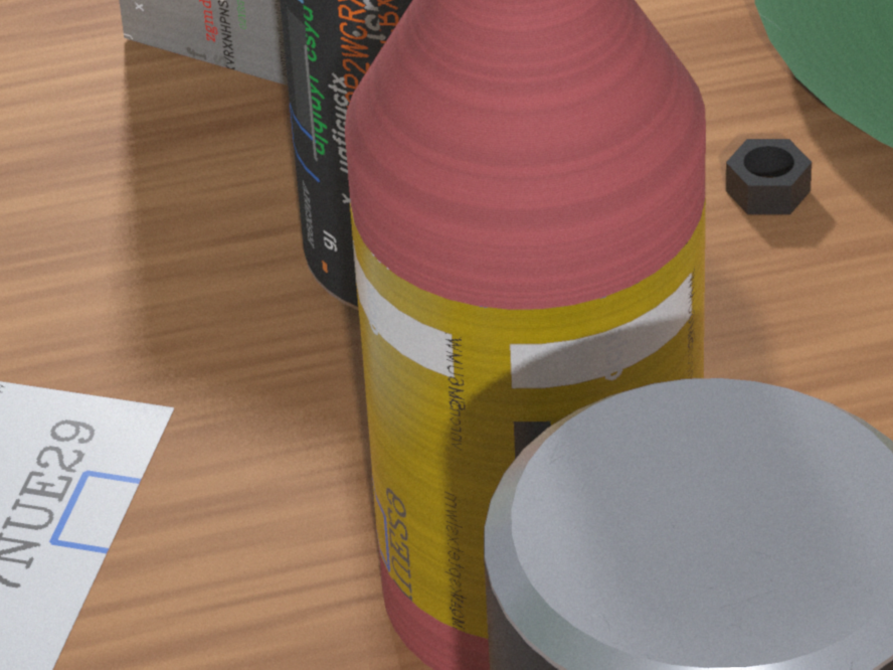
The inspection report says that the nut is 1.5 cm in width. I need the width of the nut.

1.5 cm

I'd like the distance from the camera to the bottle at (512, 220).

About 43.4 cm

